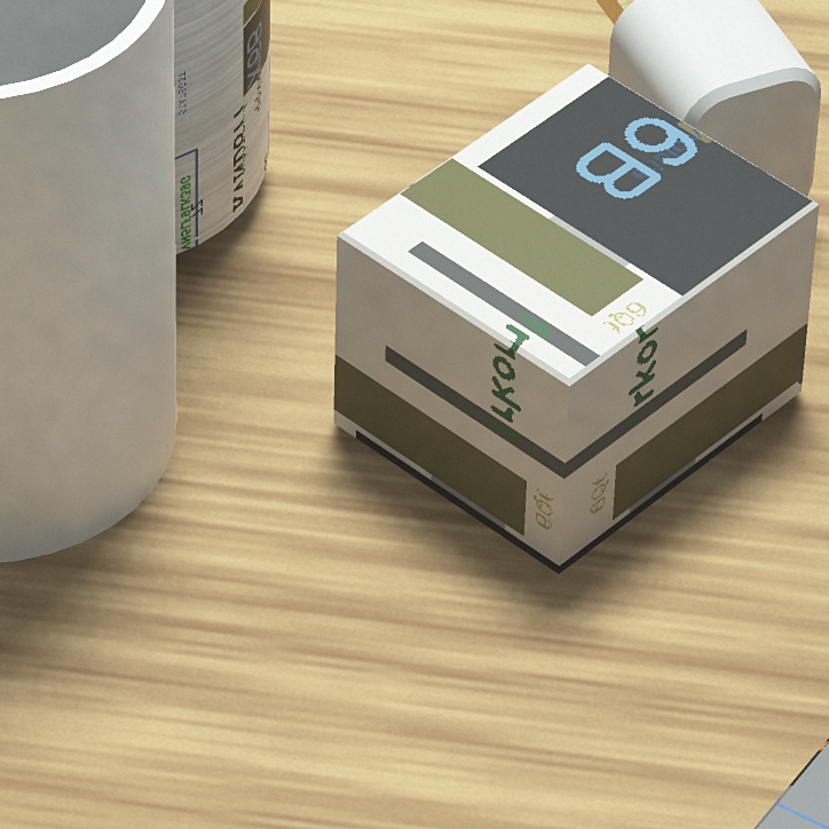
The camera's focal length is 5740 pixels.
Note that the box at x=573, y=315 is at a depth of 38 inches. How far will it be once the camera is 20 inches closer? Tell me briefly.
That comes to 18 inches.
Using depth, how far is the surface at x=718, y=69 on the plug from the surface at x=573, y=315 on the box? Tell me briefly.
I get 3 inches.
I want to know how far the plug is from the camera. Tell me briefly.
It's 40 inches away.
